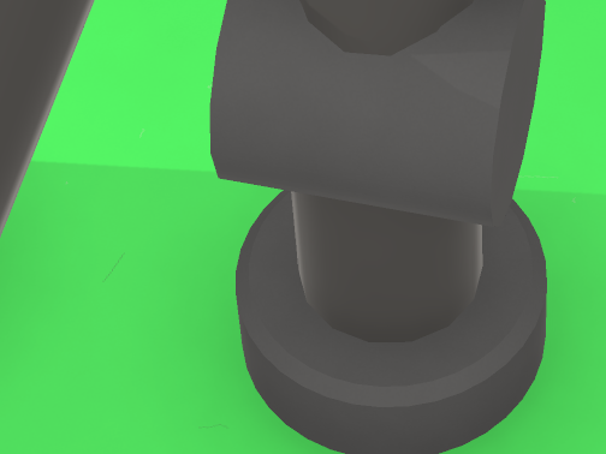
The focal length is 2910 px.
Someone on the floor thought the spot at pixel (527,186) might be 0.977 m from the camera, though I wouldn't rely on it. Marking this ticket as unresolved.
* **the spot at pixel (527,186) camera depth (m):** 0.868
